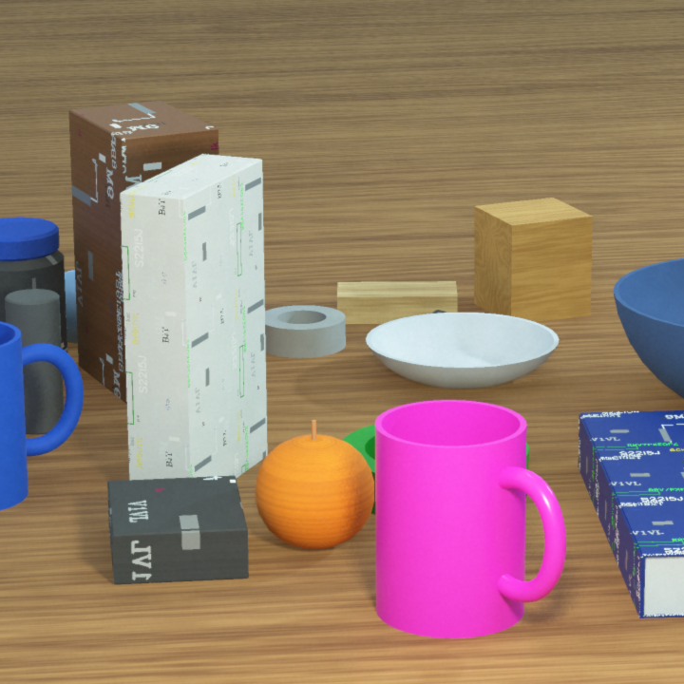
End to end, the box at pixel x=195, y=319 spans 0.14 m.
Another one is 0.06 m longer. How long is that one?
0.2 m
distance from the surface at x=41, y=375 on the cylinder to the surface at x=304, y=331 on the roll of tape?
~0.17 m
